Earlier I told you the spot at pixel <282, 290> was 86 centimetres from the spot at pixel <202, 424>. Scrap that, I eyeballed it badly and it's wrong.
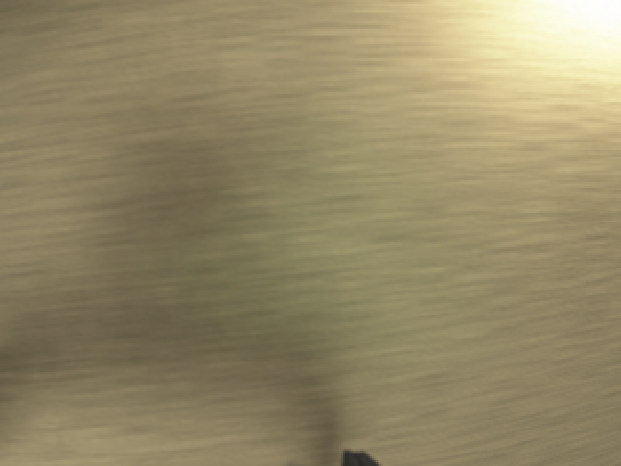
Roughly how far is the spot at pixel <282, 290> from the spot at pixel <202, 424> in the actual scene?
Roughly 2.9 centimetres
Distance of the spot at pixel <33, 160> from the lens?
Roughly 8.4 centimetres
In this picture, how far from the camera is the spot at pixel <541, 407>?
Roughly 10.9 centimetres
